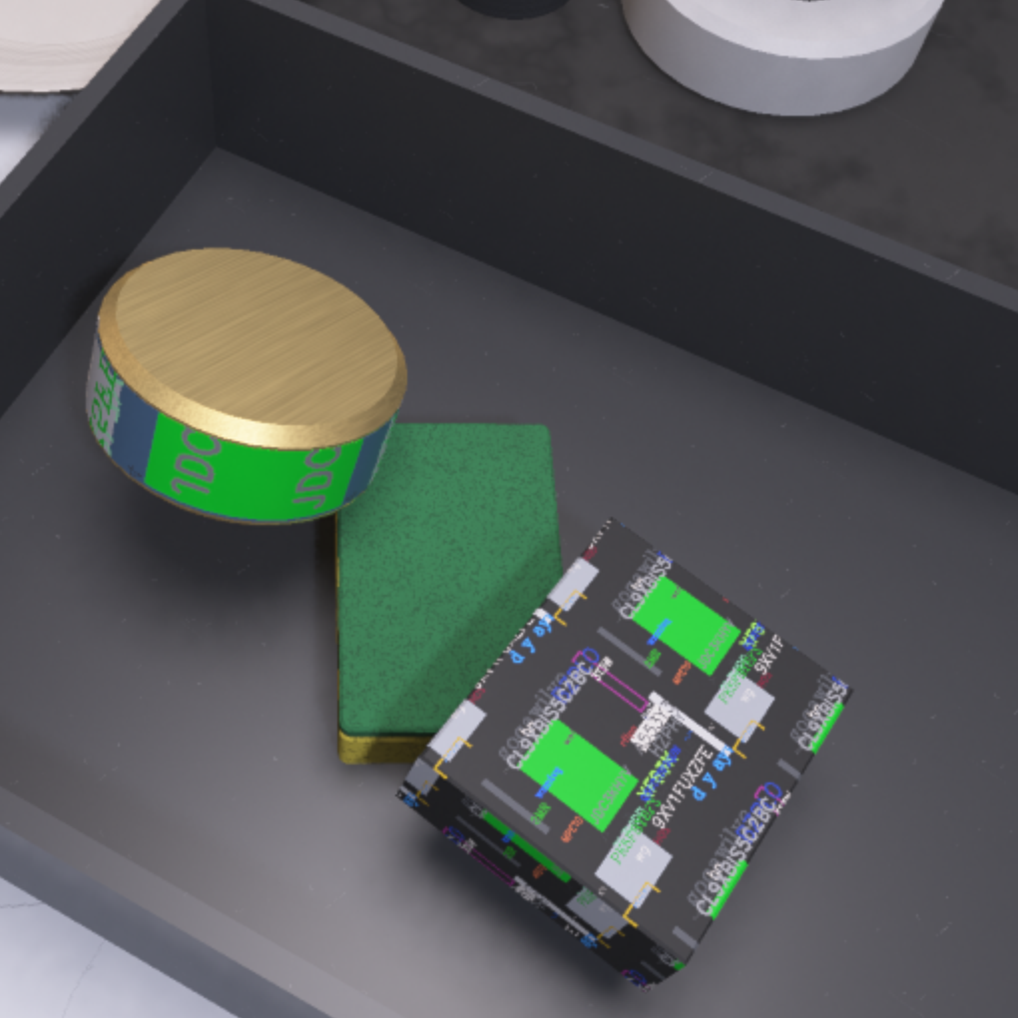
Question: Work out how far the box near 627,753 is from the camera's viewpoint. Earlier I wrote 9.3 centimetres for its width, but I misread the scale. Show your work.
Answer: Actual size: about 7.5 cm
Opposite edges: (506, 649), (756, 847)
Apparent size = sqrt((756 - 506)^2 + (847 - 649)^2) = 319 px
Focal length: about 1440 px
Distance = focal length * actual size / apparent size = 1440 * 7.5 / 319 = 33.9 cm
